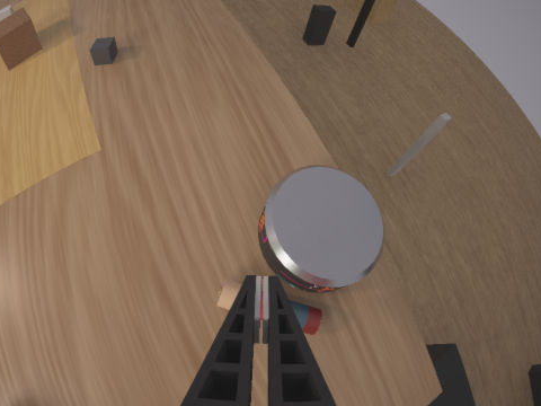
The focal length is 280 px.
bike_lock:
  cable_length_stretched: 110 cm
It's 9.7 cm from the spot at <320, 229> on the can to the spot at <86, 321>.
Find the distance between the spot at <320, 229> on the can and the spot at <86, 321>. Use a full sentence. The straight-line distance between the spot at <320, 229> on the can and the spot at <86, 321> is 9.7 cm.
